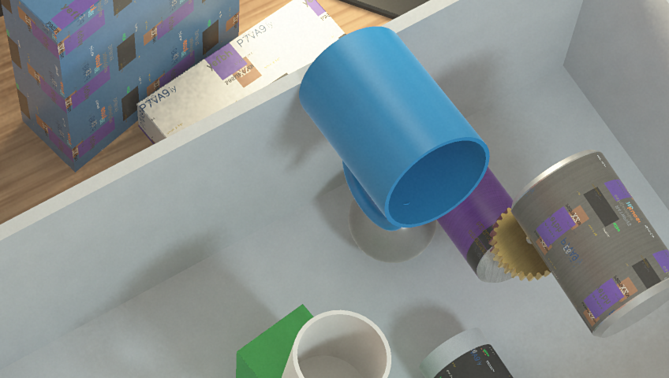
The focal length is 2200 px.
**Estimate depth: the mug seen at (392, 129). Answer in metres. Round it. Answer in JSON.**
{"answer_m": 1.4}

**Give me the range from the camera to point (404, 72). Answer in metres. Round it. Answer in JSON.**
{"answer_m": 1.5}

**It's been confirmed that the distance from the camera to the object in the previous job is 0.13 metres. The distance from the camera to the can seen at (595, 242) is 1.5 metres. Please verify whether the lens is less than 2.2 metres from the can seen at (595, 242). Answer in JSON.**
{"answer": true}

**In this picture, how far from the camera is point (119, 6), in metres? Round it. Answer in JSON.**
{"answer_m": 1.6}

